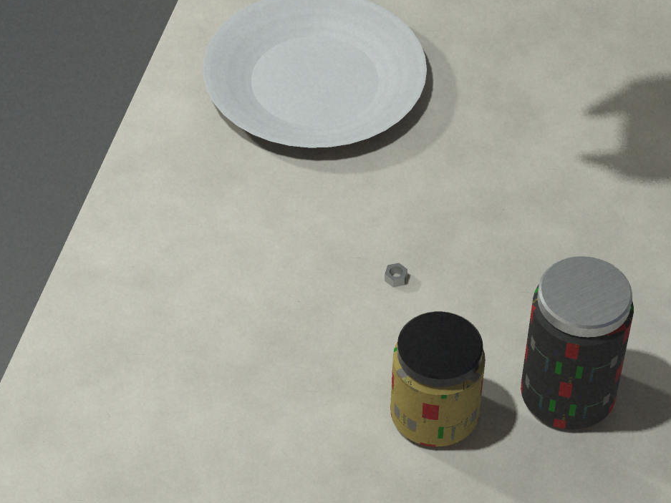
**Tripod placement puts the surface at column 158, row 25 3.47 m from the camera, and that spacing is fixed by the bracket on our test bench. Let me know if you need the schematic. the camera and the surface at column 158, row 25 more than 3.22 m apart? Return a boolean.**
True

